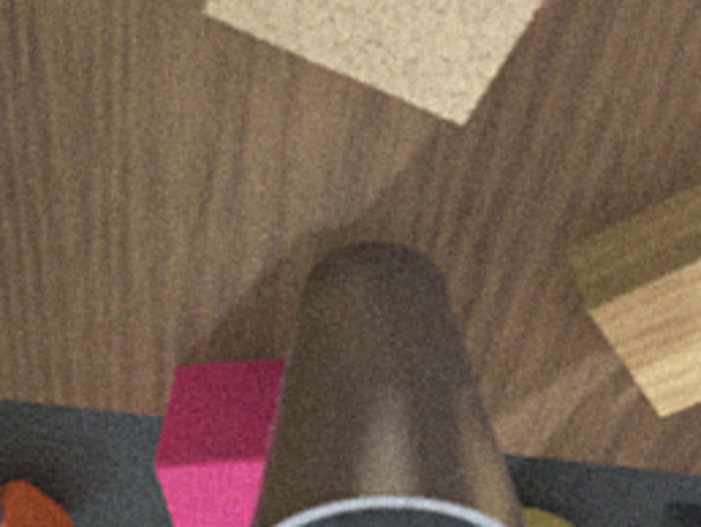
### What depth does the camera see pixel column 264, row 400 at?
Maybe 10.9 inches.

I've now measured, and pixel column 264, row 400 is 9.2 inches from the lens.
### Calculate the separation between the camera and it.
The stated value is 9.2 inches.

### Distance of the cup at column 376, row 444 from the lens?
That's 6.3 inches.

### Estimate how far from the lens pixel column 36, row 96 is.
It's 7.5 inches away.

